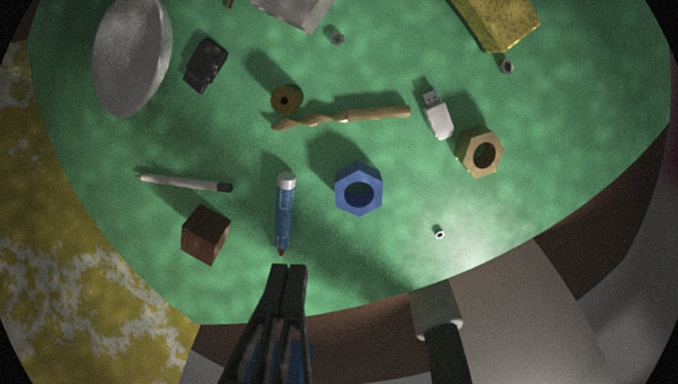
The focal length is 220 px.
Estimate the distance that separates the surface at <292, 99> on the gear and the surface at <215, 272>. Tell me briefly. Around 26.9 cm.
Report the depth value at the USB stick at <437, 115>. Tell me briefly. Roughly 15.5 cm from the viewpoint.
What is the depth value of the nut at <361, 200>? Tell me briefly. The camera is 19.6 cm from the nut at <361, 200>.
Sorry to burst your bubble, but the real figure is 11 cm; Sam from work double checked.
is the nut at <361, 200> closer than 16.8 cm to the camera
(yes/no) yes
